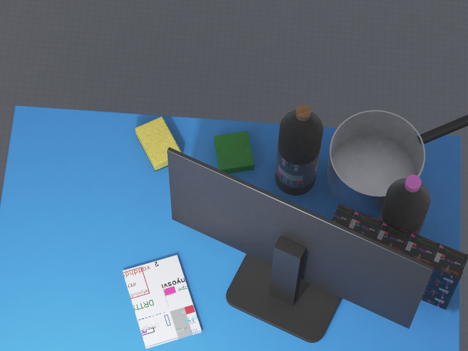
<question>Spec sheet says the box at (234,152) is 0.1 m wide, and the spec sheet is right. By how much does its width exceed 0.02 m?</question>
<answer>That would be 0.08 m.</answer>
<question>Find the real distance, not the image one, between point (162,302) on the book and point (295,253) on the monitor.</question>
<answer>Between point (162,302) on the book and point (295,253) on the monitor, the distance is 0.49 m.</answer>
